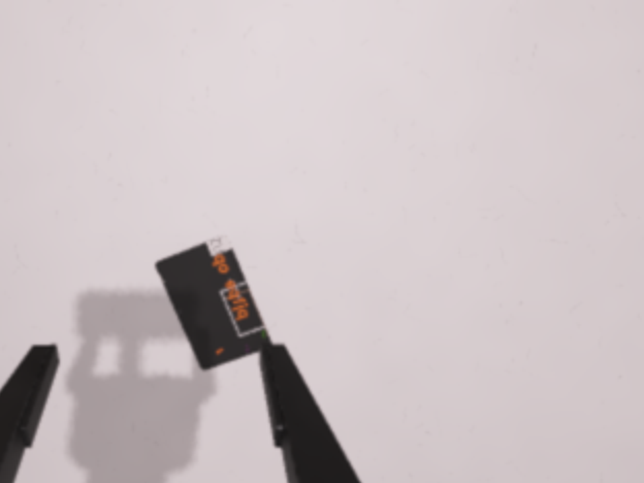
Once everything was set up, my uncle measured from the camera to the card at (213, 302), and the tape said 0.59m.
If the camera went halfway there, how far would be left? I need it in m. 0.295m.
